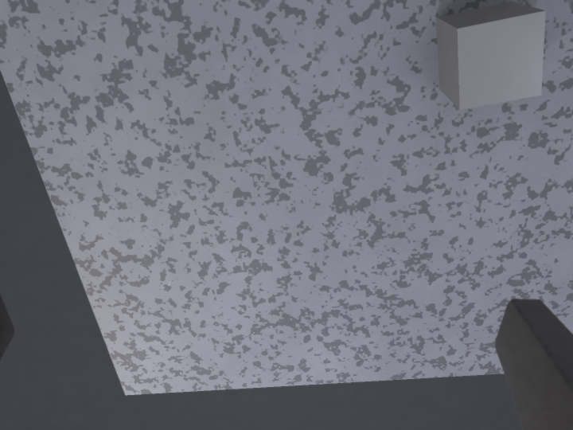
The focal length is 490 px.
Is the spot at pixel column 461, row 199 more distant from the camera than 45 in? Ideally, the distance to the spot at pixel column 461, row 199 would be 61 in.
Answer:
no
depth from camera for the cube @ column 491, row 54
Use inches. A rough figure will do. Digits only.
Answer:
9
